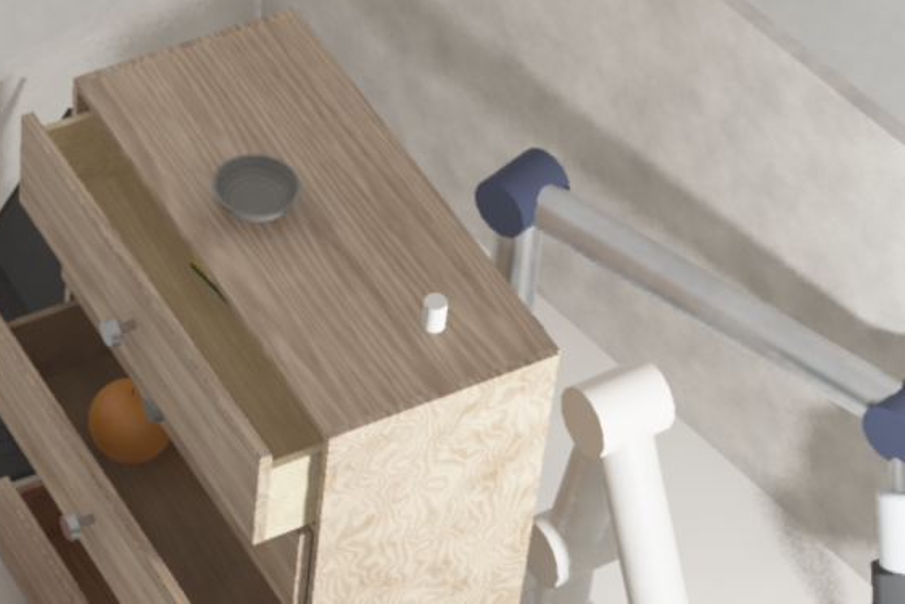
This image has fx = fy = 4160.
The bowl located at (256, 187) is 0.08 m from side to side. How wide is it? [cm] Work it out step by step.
Actual size = 8.0 cm (given)
There's nothing to calculate: the width is 8.0 cm.
